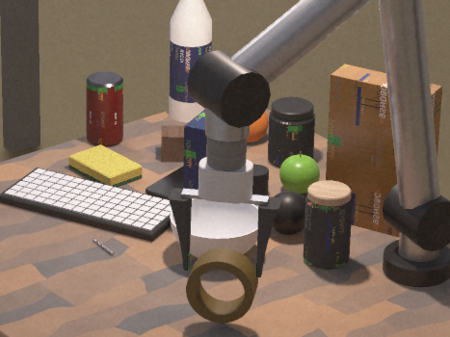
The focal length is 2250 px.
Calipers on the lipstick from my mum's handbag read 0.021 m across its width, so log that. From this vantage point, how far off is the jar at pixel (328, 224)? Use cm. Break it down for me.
Real size ~ 7.2 cm
Endpoints: (305, 223), (350, 226)
Size in pixels = sqrt((350 - 305)**2 + (226 - 223)**2) = 45 px
Depth = focal length * real size / size in pixels = 2250 * 7.2 / 45 = 360.0 cm
